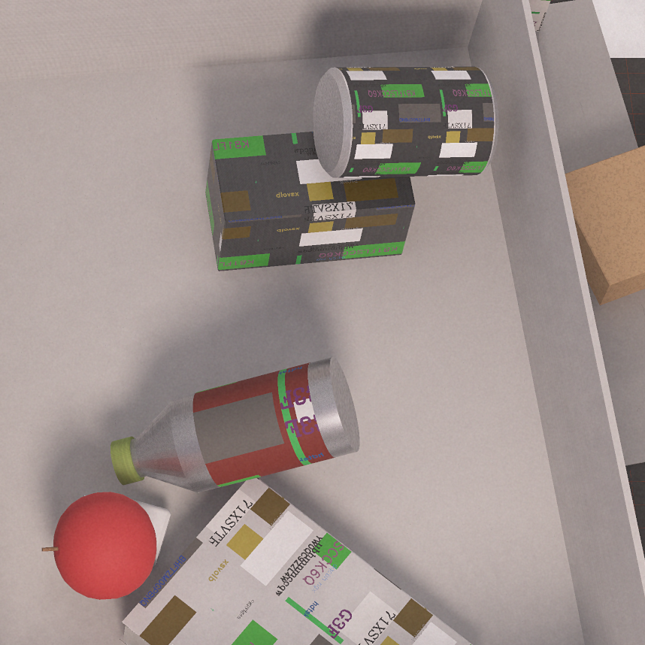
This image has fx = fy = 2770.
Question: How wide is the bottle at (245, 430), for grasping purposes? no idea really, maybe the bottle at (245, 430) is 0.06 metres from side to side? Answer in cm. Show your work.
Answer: Depth ≈ 180.4 cm
Opposite edges: (220, 385), (245, 480)
Apparent size = √((245 - 220)² + (480 - 385)²) = 98 px
Physical size = depth × apparent size / focal length = 180.4 × 98 / 2770 = 6.4 cm
